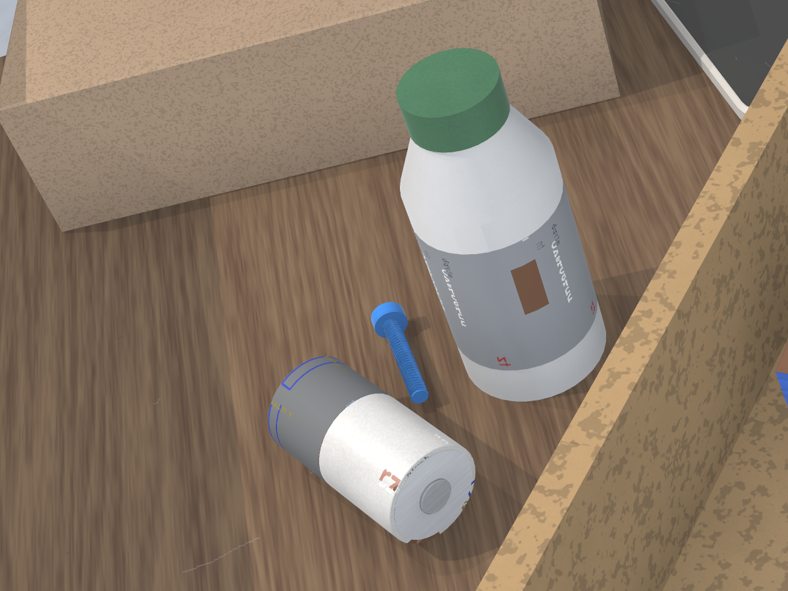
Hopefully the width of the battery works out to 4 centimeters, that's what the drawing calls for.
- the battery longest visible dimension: 7 centimeters
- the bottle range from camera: 50 centimeters
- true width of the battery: 3 centimeters
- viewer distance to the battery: 51 centimeters
